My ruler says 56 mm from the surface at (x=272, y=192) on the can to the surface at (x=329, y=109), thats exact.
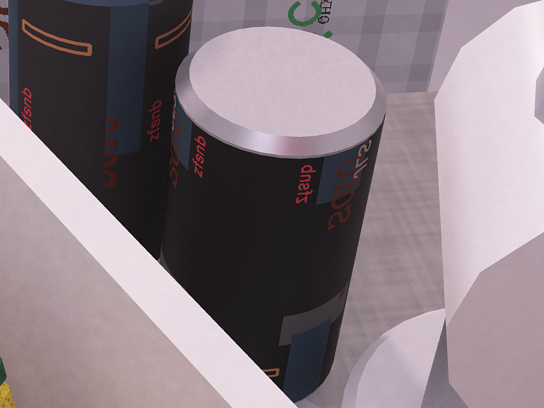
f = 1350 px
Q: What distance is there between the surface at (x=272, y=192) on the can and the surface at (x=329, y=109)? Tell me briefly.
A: It's 56 mm, as stated.
